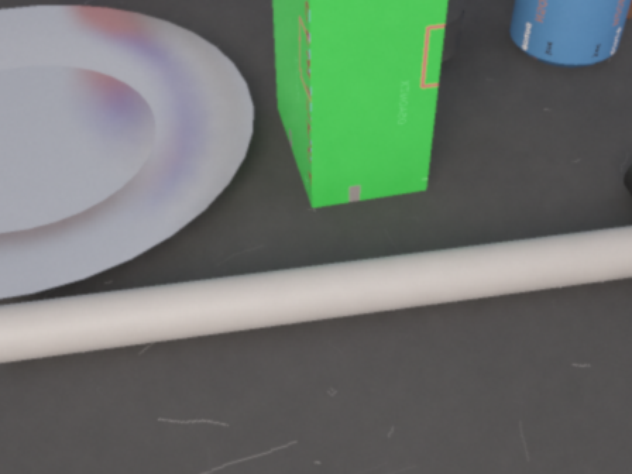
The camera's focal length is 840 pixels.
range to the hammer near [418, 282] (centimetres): 37.5
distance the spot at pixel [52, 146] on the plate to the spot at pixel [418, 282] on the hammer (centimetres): 23
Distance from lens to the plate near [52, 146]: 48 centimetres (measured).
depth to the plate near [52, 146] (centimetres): 48
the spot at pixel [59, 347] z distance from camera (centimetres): 36.3
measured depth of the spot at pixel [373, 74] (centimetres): 39.6
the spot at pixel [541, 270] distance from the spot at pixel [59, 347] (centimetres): 21.8
